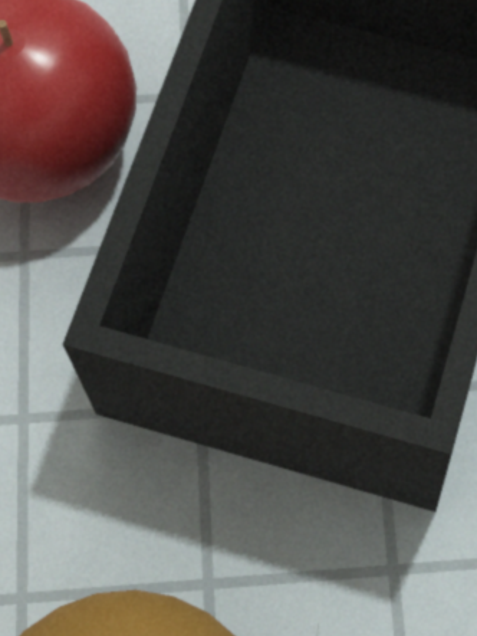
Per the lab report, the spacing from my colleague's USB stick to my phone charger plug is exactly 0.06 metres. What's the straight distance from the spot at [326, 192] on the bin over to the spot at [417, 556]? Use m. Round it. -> Around 0.12 metres, point to point.
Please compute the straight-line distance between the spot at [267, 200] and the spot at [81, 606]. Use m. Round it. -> approx 0.15 metres
